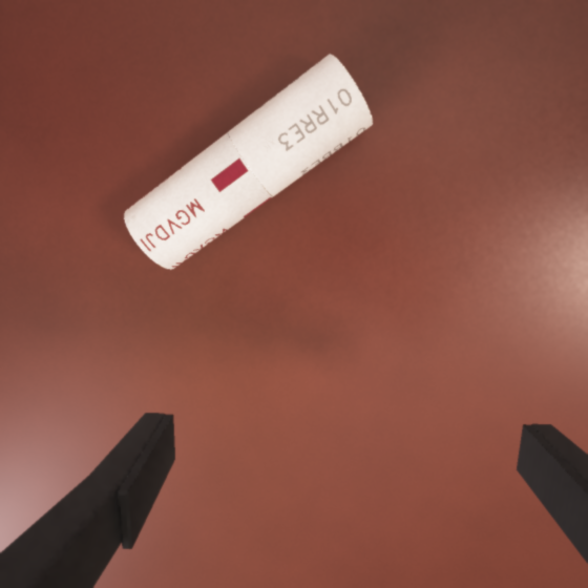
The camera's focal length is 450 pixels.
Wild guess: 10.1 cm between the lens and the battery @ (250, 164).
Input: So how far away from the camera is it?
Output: 11.6 cm
